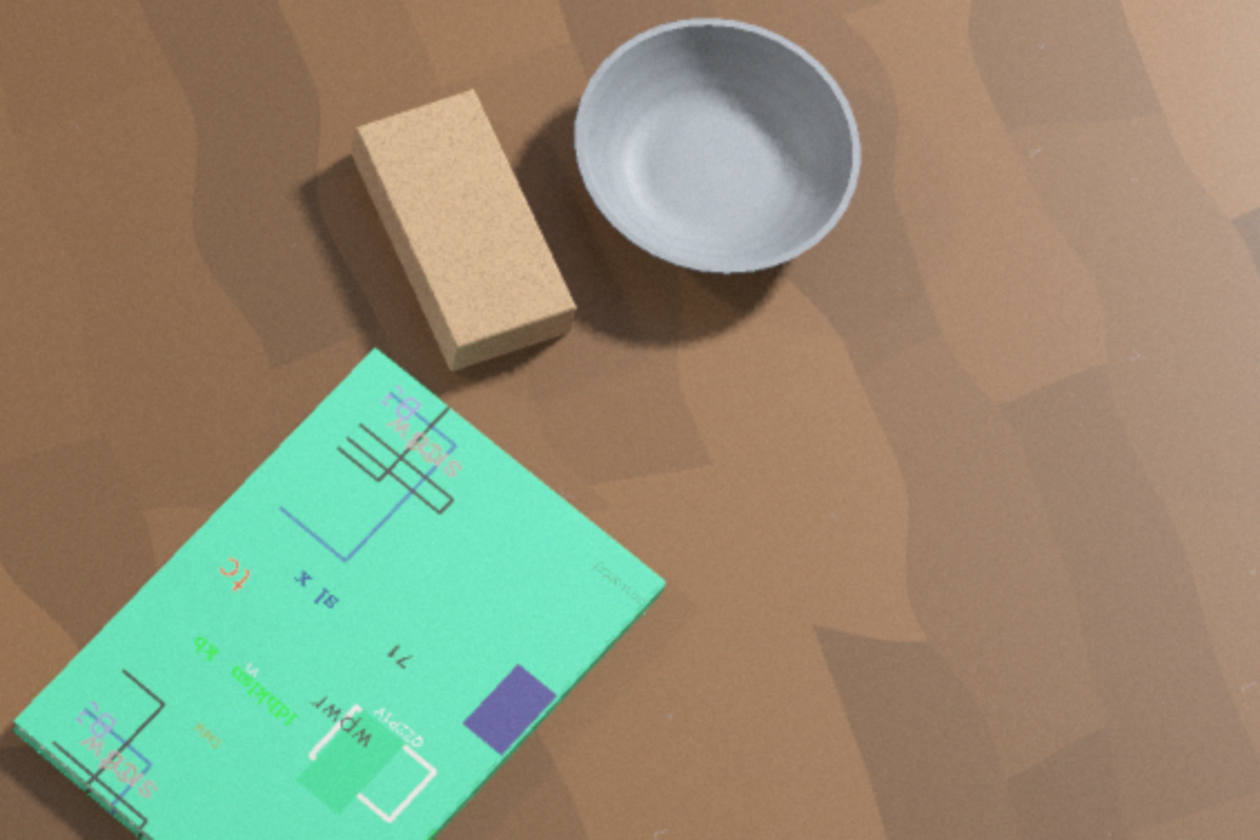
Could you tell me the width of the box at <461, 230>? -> roughly 0.06 meters
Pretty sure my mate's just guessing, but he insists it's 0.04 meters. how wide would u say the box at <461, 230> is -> roughly 0.06 meters
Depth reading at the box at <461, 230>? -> roughly 2.81 meters
